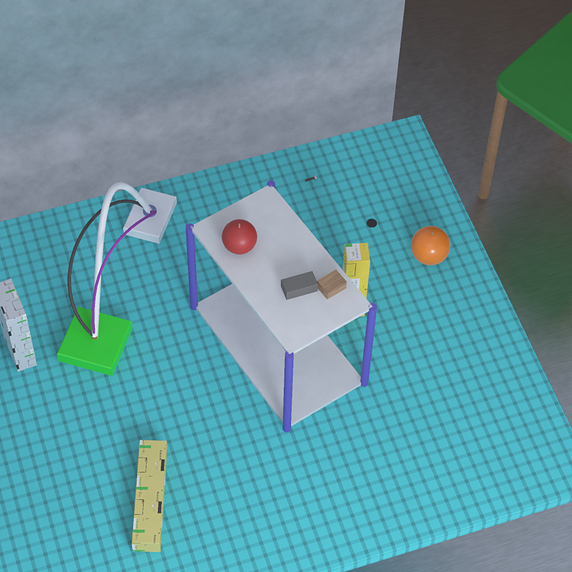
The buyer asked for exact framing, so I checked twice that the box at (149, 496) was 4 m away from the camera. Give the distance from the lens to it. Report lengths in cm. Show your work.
Distance ≈ 400.0 cm (your figure)
Answer: 400.0 cm
